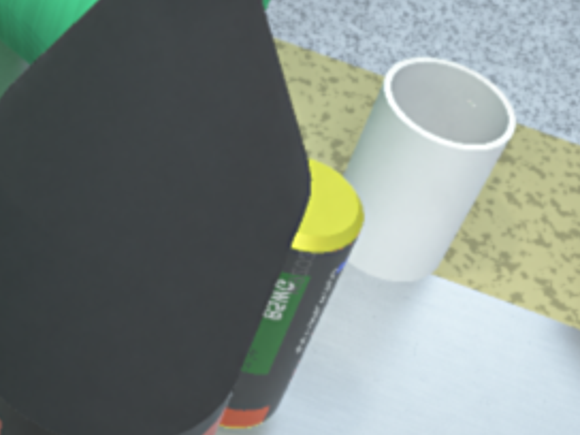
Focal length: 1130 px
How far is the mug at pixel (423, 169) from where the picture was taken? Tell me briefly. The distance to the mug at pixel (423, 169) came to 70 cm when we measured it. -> 70 cm from the camera.
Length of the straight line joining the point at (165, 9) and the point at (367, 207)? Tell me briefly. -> I get 43.8 cm.
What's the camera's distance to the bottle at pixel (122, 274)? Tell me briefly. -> The camera is 33.6 cm from the bottle at pixel (122, 274).
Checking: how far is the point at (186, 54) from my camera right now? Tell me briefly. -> It's 31.6 cm away.
